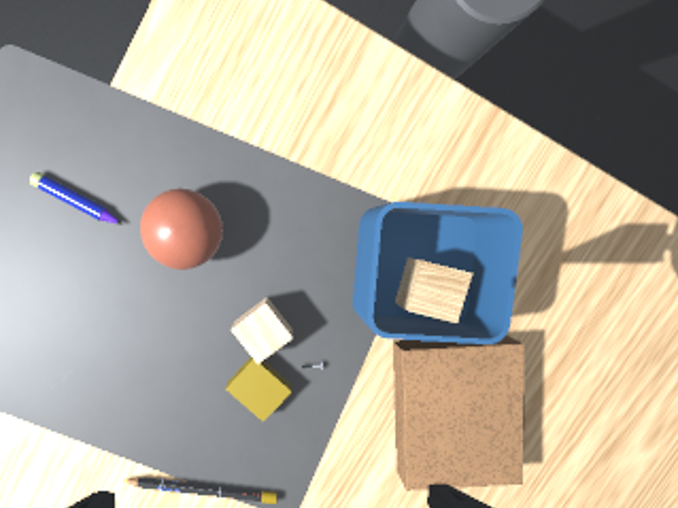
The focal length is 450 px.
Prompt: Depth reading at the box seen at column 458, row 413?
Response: about 40.1 centimeters

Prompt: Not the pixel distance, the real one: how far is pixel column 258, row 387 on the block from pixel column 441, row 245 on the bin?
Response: about 20.9 centimeters

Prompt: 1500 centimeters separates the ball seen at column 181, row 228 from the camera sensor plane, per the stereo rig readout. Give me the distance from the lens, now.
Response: It looks closer to 33.3 centimeters, so I'd double-check that 1500 centimeters.

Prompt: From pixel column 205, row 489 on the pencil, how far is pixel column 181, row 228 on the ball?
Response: about 25.4 centimeters

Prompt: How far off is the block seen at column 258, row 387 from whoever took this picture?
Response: about 39.2 centimeters

